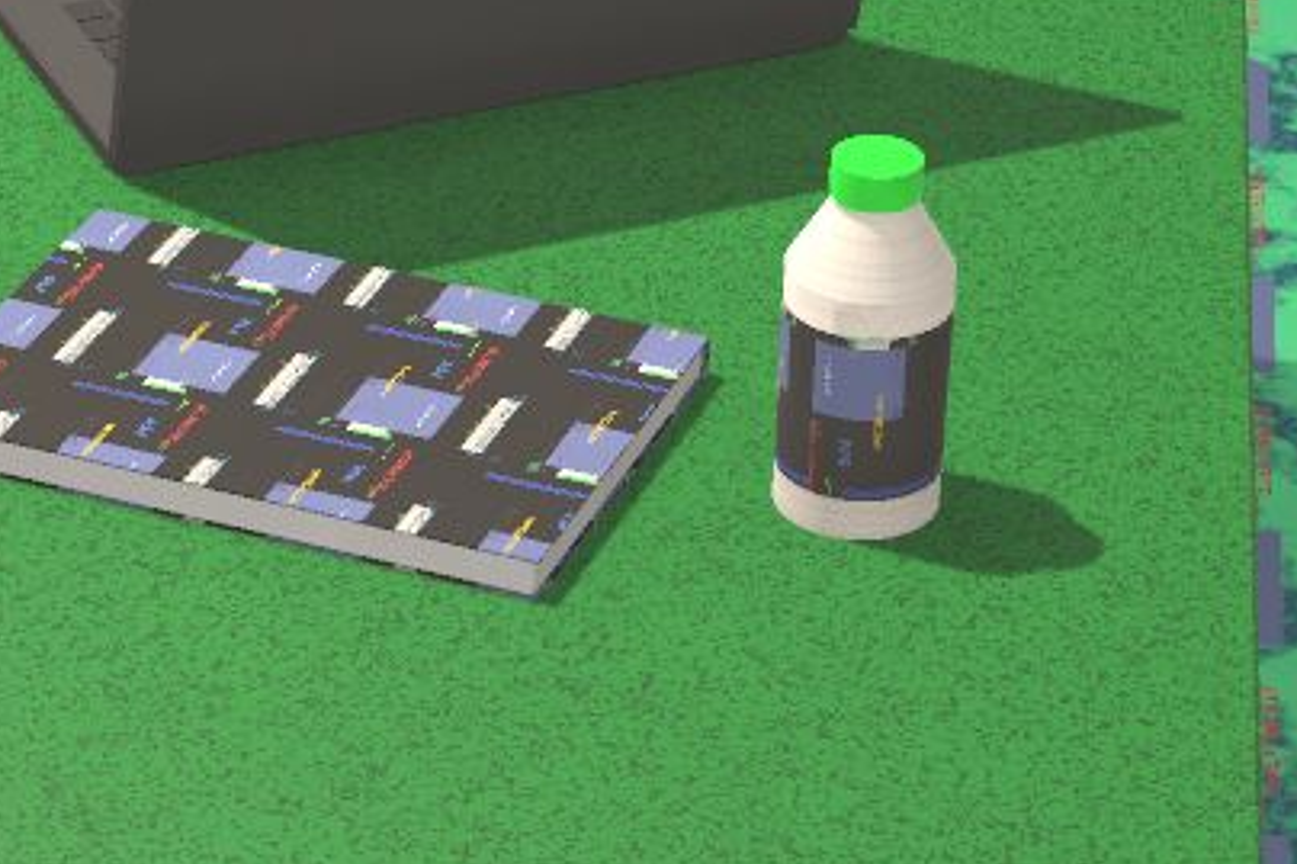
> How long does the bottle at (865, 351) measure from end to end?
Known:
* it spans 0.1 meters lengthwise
0.1 meters
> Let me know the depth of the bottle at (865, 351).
1.18 meters
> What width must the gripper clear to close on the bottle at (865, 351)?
0.04 meters
